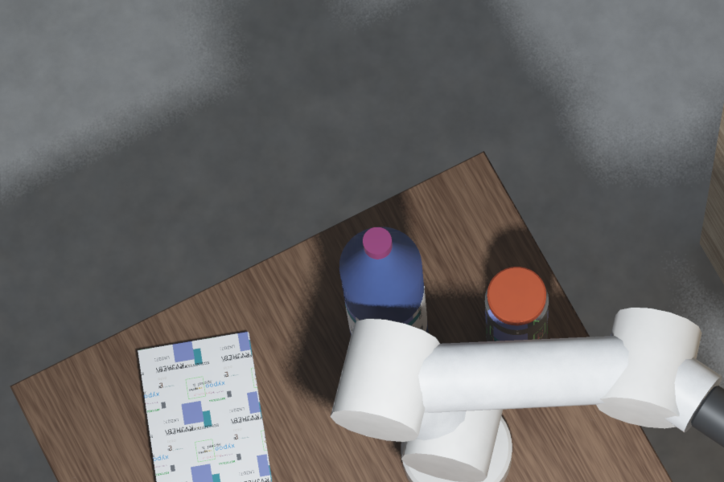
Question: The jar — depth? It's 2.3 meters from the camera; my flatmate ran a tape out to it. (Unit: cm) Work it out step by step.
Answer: Depth ≈ 230.0 cm (your figure)
Answer: 230.0 cm
